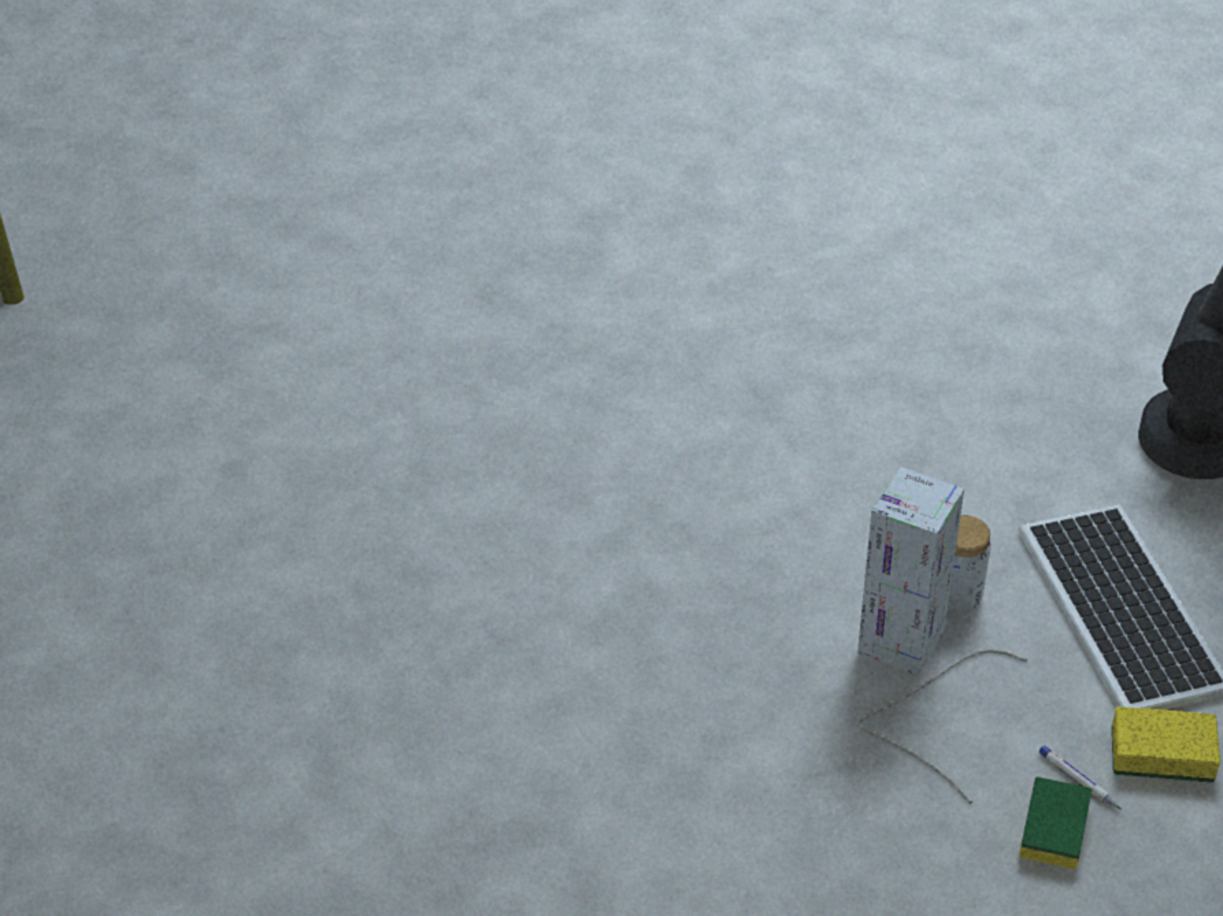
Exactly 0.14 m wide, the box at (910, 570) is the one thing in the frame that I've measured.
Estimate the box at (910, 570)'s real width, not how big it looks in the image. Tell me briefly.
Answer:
The box at (910, 570) has a width of 0.14 m.
